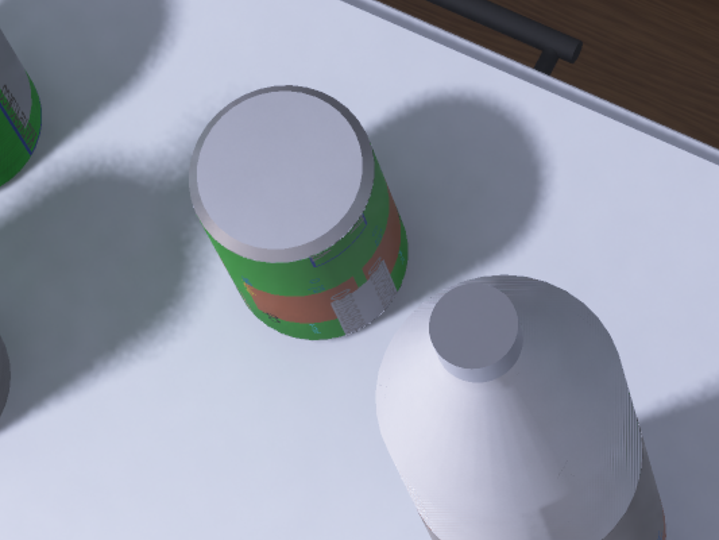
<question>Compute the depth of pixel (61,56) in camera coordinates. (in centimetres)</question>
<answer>Roughly 179 cm.</answer>
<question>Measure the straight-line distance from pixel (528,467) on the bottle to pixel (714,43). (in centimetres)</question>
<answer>Roughly 73 cm.</answer>
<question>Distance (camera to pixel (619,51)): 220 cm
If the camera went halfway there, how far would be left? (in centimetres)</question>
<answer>110 cm.</answer>
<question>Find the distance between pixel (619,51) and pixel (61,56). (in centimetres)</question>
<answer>Roughly 45 cm.</answer>
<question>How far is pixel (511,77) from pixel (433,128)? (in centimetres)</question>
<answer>Roughly 4 cm.</answer>
